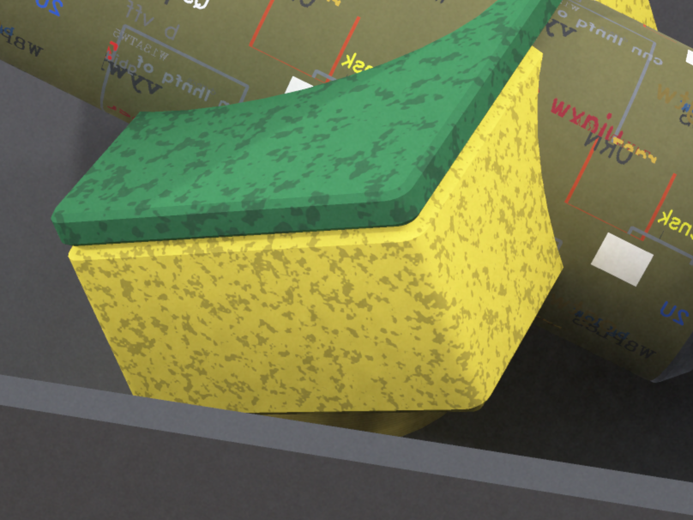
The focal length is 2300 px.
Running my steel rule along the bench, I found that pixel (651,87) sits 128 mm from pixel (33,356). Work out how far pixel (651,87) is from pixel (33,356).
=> 128 mm
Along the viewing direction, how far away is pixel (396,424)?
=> 397 mm
